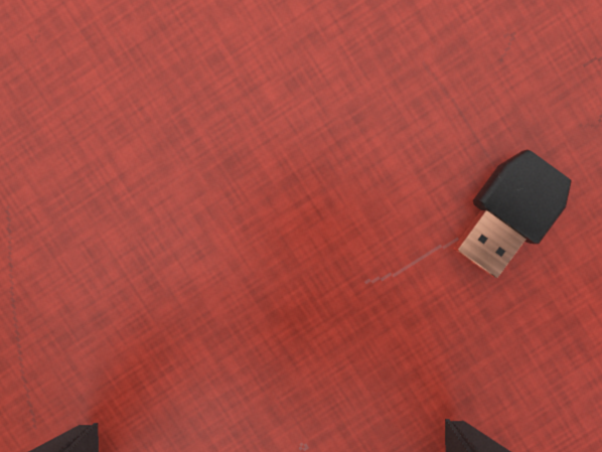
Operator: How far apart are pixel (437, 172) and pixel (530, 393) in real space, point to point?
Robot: 2.4 in.
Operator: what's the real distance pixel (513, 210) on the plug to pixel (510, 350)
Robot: 1.4 in.
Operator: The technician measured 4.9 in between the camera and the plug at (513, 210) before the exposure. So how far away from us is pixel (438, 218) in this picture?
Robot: 5.2 in.
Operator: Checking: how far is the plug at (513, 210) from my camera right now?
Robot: 4.9 in.
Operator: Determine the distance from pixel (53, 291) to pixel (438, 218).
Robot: 3.9 in.
